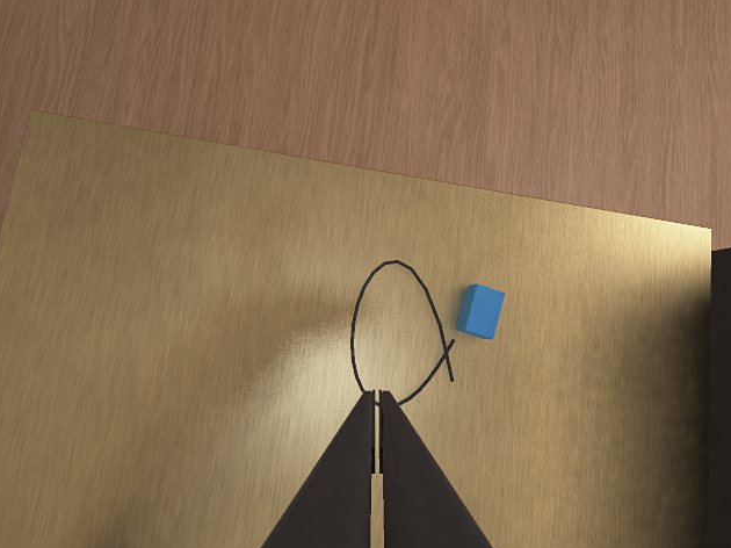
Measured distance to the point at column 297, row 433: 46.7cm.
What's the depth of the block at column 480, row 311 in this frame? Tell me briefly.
48.2cm from the camera.

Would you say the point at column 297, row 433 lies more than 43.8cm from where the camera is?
Yes.

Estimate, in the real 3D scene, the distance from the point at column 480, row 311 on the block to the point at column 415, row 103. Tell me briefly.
I get 138.9cm.

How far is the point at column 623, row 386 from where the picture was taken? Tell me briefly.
52.8cm.

